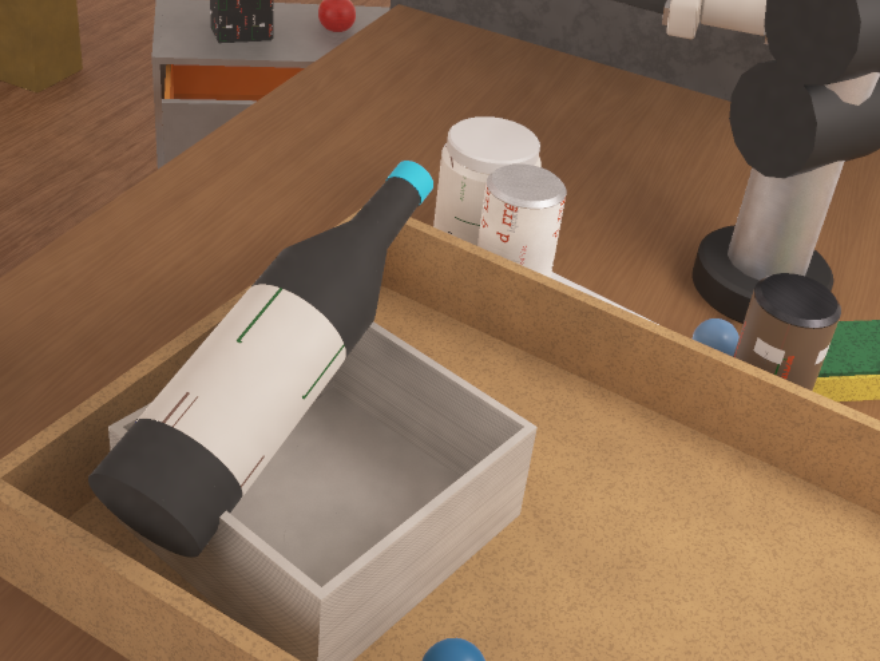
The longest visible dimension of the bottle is 12 inches.
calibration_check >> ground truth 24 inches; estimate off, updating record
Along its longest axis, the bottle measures 24 inches.
